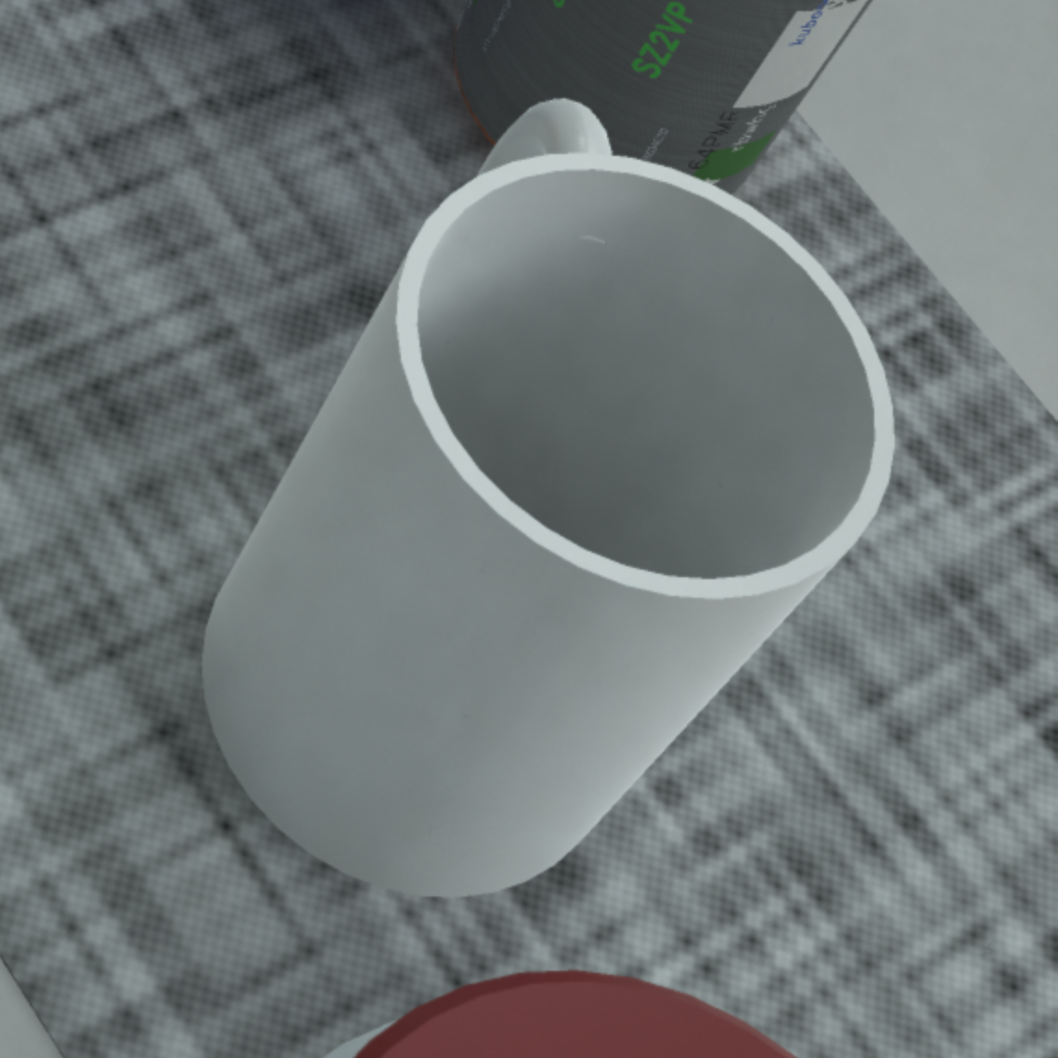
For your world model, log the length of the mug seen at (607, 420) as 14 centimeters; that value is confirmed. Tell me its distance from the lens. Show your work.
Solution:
Physical size = 14.0 cm, as given
Edge pixels: (260, 807), (778, 227)
Size in pixels = √((778 − 260)² + (807 − 227)²) = 778 px
Focal length ≈ 2740 px
Depth = focal length × physical size / size in pixels = 2740 × 14.0 / 778 = 49.3 cm
